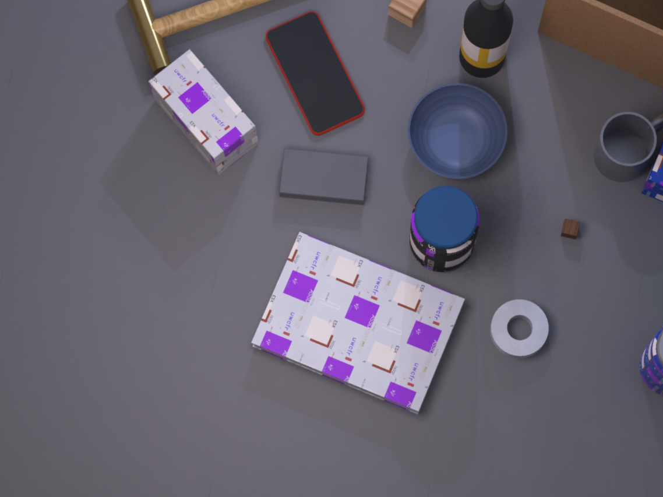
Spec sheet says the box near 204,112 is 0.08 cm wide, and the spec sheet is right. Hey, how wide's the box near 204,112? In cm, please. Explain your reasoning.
0.08 cm can't be right, so I'll go by the picture.
Distance: about 246.9 cm
Opposite edges: (181, 131), (226, 92)
Size in the image = sqrt((226 - 181)^2 + (131 - 92)^2) = 60 px
Focal length: about 1980 px
Actual size = distance * size in the image / focal length = 246.9 * 60 / 1980 = 7.5 cm
